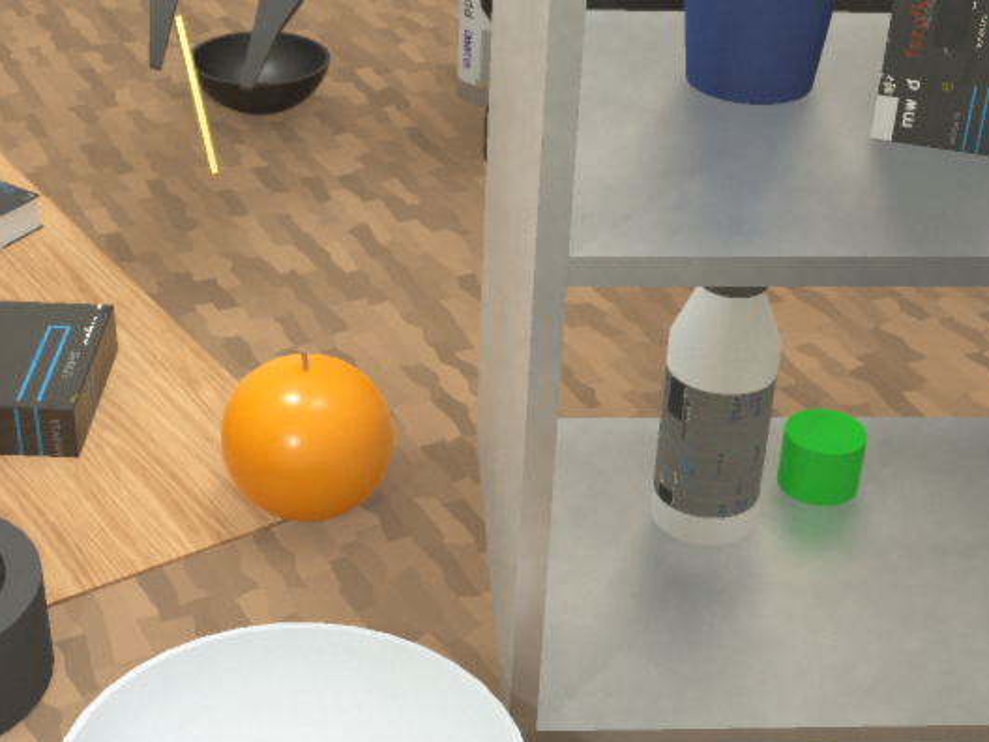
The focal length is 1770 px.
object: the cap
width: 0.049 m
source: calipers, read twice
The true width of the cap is 0.049 m.
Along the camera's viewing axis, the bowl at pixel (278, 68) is 1.659 m out.
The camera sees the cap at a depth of 1.085 m.
